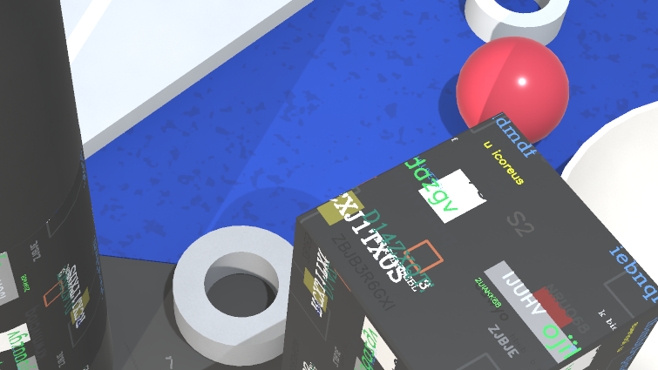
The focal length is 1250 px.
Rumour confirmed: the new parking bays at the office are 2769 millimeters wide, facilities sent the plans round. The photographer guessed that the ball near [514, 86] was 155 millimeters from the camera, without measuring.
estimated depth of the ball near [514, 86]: 567 millimeters.
